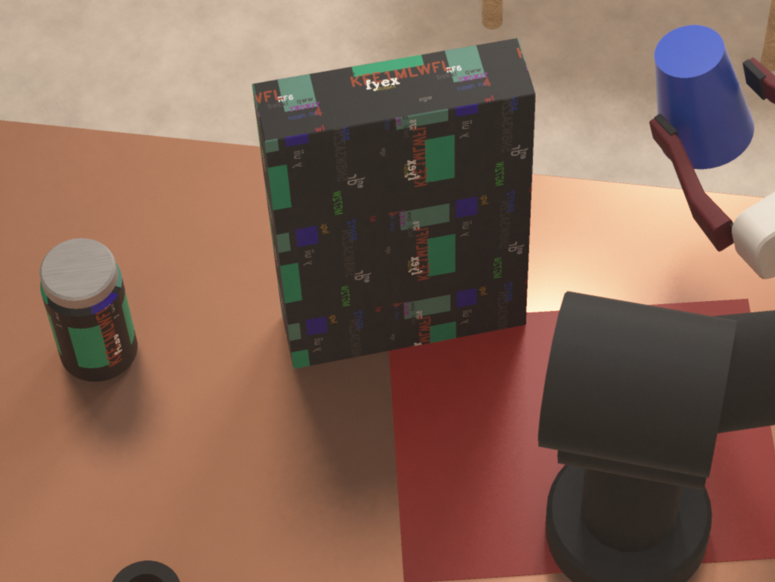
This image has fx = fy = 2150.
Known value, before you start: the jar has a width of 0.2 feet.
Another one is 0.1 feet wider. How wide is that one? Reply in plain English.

It works out to 0.3 feet.

